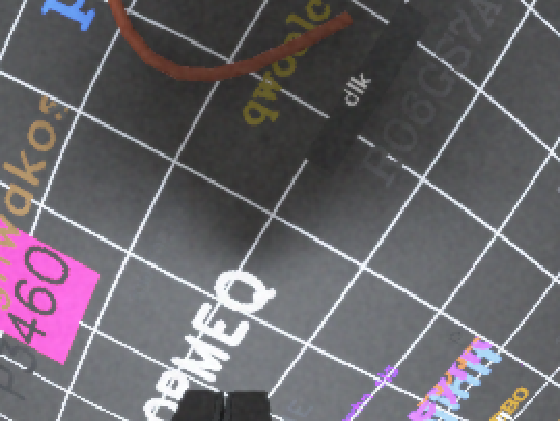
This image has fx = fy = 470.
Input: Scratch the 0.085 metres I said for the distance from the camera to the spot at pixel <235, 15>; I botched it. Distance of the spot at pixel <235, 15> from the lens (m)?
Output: 0.115 metres
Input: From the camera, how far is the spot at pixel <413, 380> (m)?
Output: 0.148 metres
